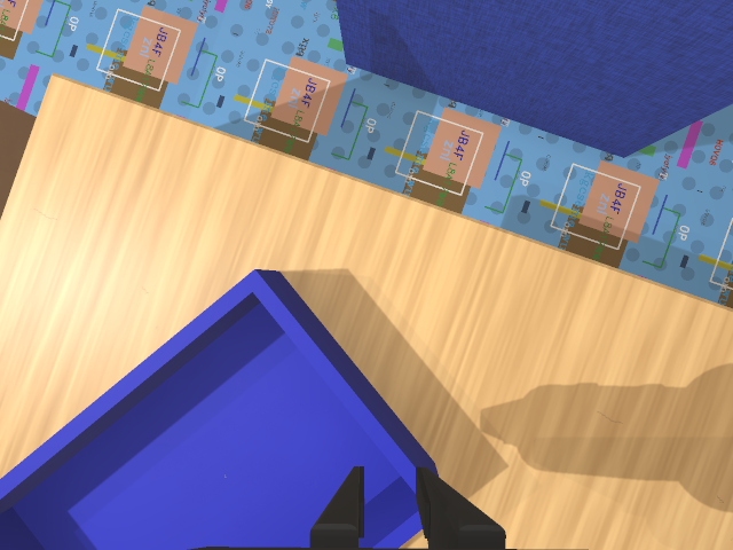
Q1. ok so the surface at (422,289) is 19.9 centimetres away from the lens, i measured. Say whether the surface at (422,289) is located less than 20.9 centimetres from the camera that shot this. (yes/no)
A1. yes

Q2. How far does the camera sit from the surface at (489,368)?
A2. 19.8 centimetres

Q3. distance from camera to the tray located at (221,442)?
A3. 19.9 centimetres

